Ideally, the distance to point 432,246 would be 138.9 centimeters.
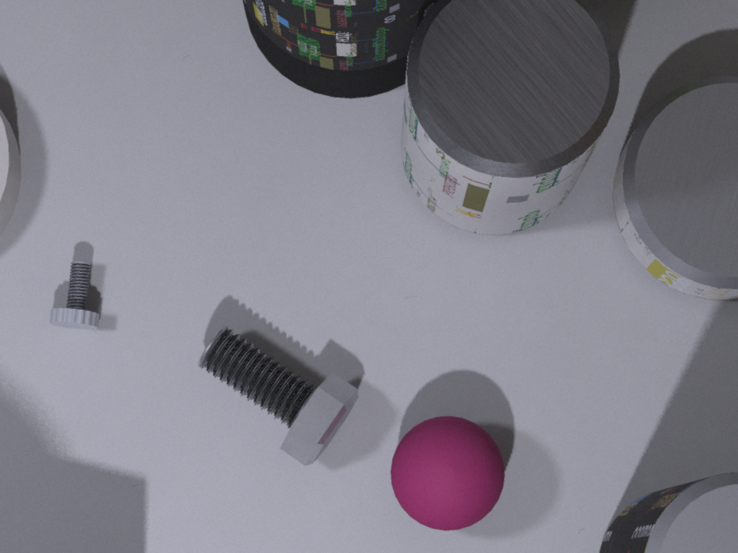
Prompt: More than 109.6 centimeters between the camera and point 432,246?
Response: no

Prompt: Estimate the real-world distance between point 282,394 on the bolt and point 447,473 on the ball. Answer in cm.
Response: 7.3

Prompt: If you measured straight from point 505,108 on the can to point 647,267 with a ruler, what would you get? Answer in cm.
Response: 12.6

